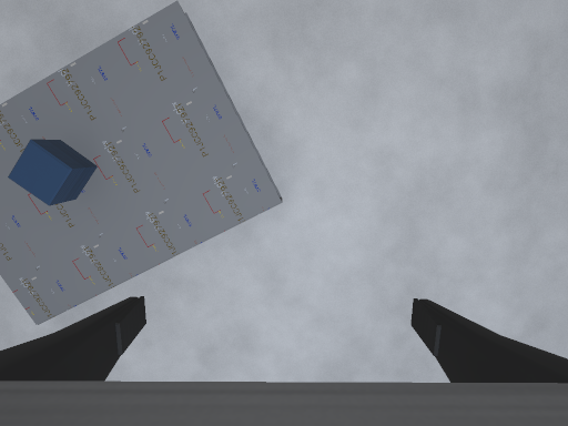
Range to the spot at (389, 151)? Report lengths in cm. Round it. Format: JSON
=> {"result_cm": 23}
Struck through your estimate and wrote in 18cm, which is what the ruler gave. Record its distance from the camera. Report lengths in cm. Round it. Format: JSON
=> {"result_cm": 18}
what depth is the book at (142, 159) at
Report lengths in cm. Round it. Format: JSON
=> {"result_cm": 17}
